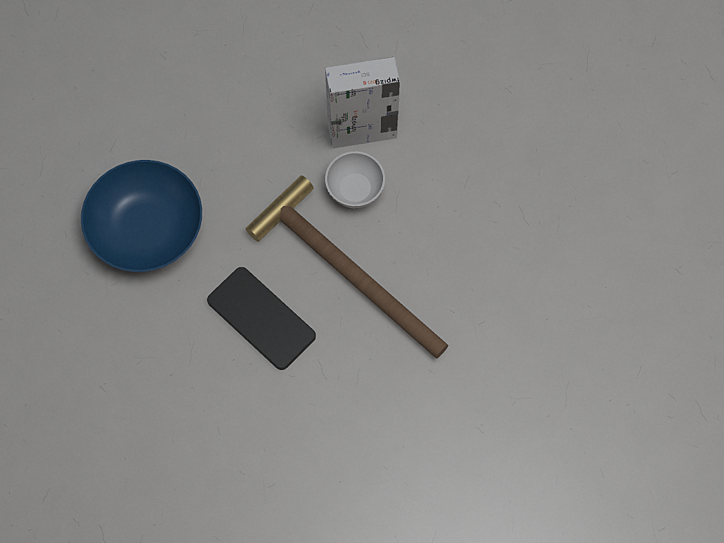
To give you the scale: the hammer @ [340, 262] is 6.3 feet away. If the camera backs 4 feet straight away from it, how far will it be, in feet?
10.3 feet
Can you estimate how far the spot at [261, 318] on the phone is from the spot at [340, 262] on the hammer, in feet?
0.4 feet
